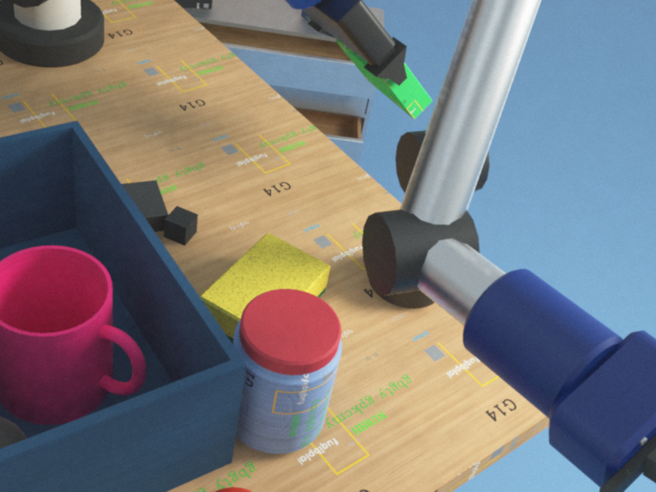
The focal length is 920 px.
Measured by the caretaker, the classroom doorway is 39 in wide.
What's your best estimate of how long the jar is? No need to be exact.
Roughly 5 in.

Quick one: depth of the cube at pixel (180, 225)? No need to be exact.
Roughly 34 in.

